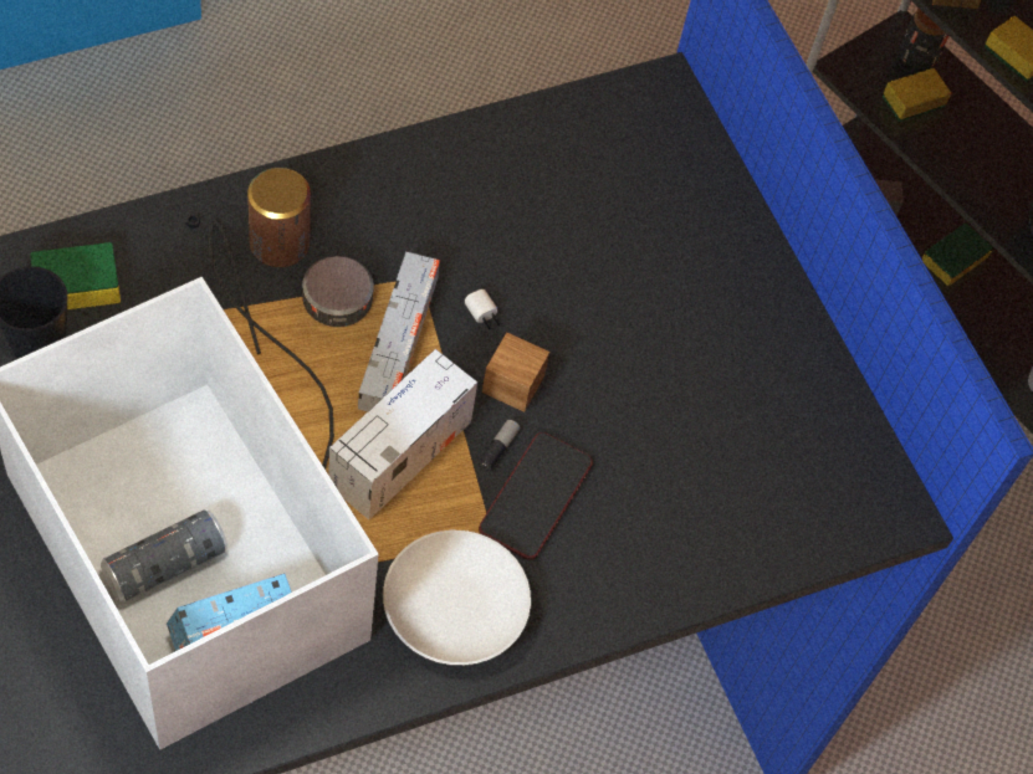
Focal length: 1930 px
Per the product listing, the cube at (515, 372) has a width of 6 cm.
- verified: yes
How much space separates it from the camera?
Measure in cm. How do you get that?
Physical span ≈ 6.0 cm (from the question)
Edges: (490, 360), (540, 383)
Span in pixels = √((540 - 490)² + (383 - 360)²) = 55 px
Distance = focal length × physical span / span in pixels = 1930 × 6.0 / 55 = 210.5 cm
